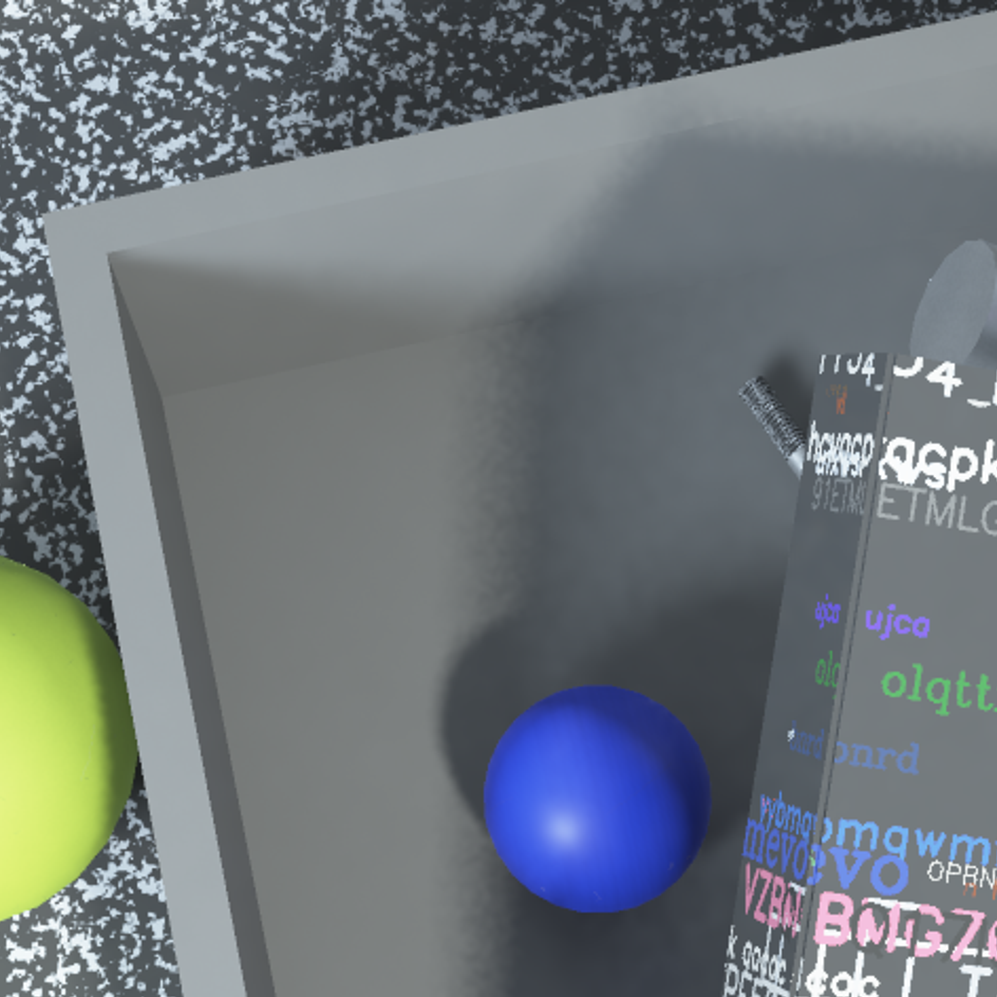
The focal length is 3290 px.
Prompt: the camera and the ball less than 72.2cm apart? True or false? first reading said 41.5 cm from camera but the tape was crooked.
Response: true

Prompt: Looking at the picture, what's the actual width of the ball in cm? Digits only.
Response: 4

